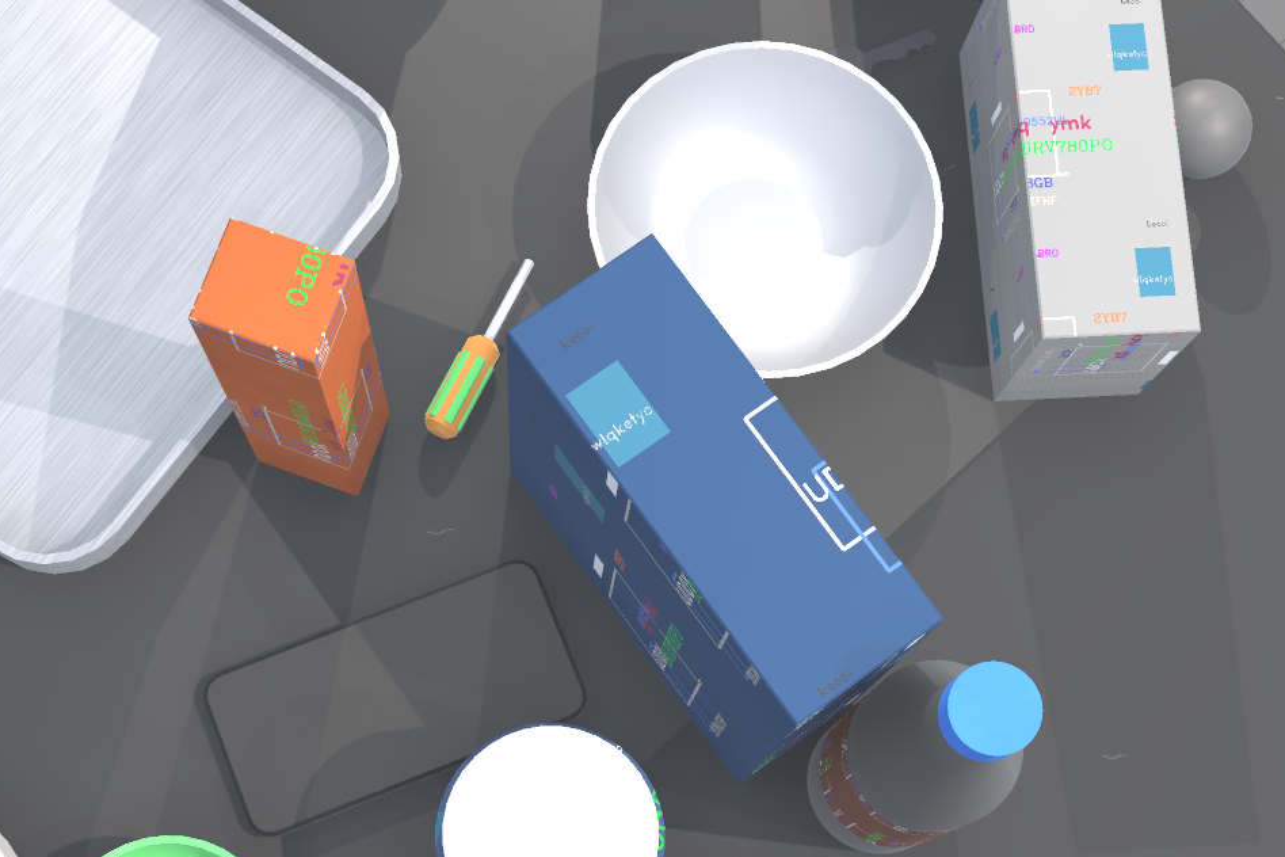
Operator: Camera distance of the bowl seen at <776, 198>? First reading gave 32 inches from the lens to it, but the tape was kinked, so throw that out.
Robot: about 37.6 inches
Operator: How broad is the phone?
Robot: about 2.8 inches
